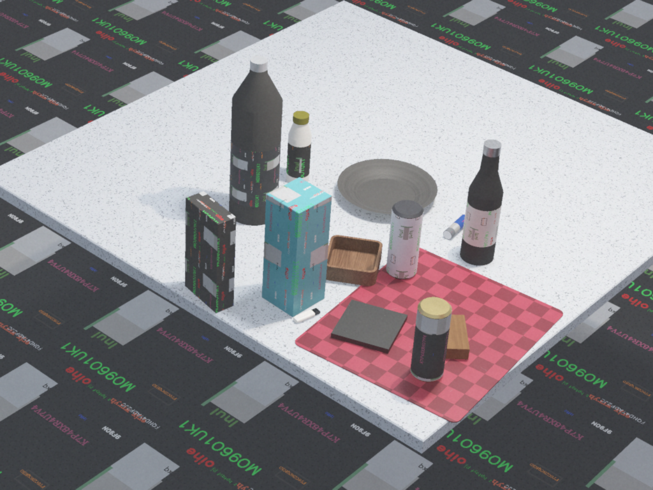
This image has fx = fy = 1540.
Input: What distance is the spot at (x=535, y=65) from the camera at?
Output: 16 ft
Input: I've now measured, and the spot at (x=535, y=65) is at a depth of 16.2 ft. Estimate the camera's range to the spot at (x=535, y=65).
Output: 16.2 ft
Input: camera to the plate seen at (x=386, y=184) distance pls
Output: 9.5 ft
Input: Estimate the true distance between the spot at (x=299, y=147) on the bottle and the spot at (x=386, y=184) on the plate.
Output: 0.6 ft
